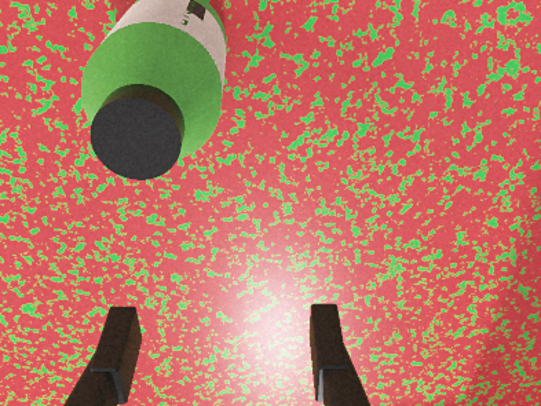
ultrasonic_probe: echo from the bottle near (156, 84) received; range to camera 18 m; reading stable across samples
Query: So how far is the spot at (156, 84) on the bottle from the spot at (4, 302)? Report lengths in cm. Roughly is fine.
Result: 26 cm.
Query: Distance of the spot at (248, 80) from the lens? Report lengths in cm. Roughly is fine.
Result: 29 cm.
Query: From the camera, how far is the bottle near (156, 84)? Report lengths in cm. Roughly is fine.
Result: 18 m can't be right. It looks like about 18 cm.
